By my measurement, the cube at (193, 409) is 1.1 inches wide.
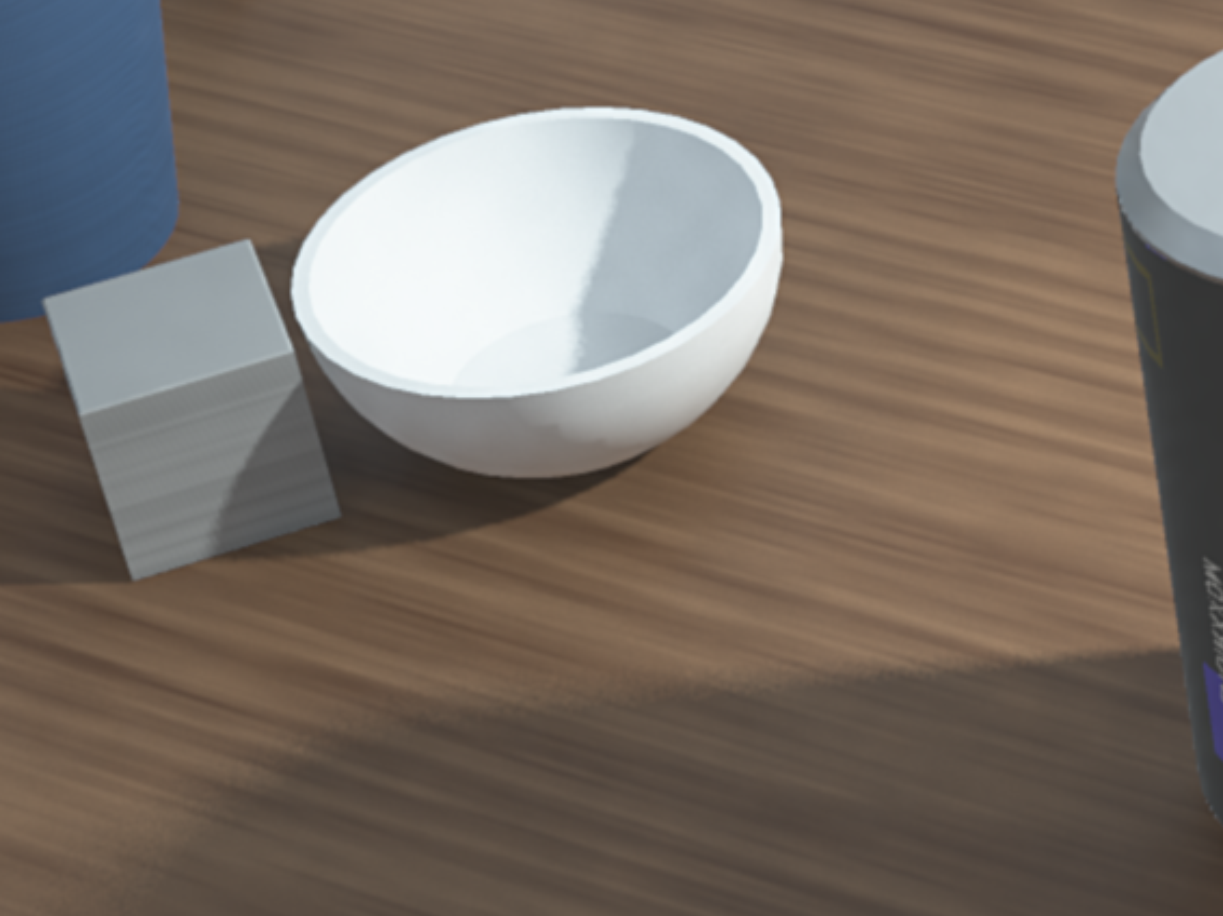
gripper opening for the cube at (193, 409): 1.1 inches.
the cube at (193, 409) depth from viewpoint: 23.3 inches.
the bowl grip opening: 2.5 inches.
